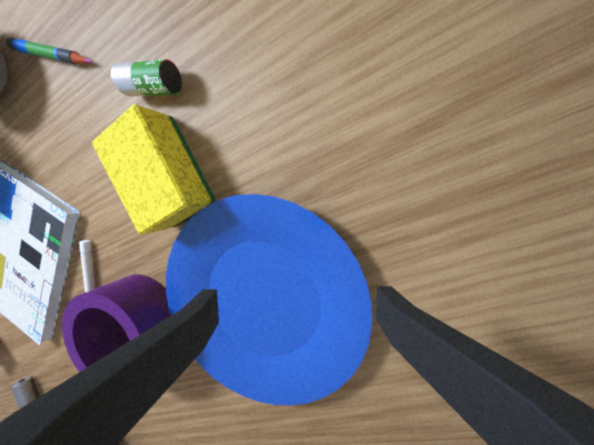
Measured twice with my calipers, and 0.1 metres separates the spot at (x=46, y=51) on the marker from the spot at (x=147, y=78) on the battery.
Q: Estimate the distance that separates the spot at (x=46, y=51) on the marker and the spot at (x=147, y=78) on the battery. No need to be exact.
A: 0.1 metres
